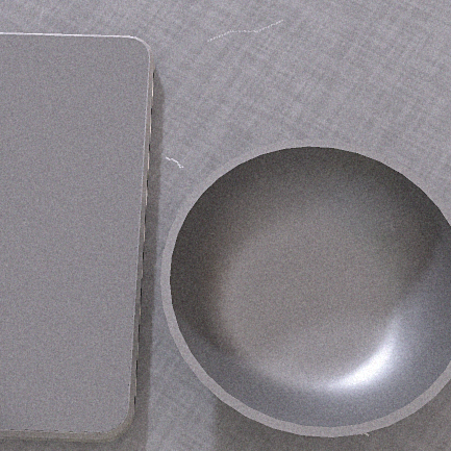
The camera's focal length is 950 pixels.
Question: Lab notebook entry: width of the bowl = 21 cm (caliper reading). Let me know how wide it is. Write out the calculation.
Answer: Physical size ≈ 21.0 cm (your figure)
No estimate is needed, so the answer is 21.0 cm.
